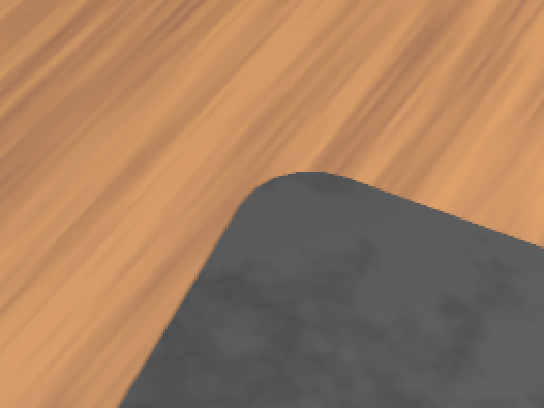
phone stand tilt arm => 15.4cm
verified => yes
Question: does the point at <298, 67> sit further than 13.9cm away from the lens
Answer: Yes.

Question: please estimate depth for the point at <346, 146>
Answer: 19.3cm.

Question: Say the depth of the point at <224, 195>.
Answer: 18.4cm.

